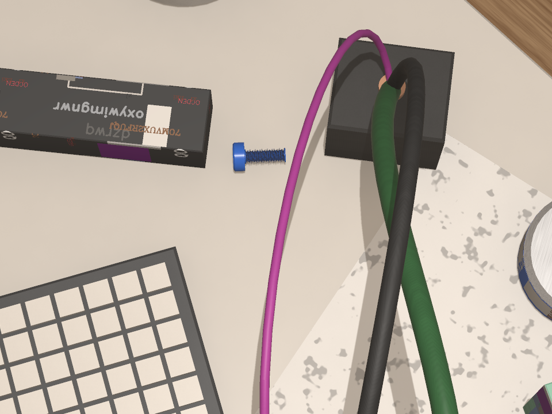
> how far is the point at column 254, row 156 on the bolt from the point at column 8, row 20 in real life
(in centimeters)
roughly 19.6 cm
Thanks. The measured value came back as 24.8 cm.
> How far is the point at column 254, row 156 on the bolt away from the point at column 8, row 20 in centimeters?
24.8 cm
